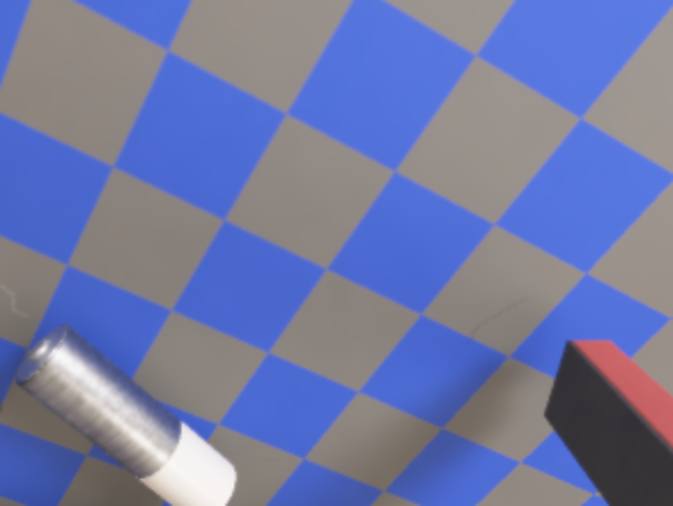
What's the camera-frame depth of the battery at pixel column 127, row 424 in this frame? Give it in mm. roughly 105 millimeters
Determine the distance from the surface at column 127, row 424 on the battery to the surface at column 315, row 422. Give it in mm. roughly 43 millimeters
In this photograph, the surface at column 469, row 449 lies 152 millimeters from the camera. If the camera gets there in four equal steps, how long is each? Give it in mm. 38 millimeters
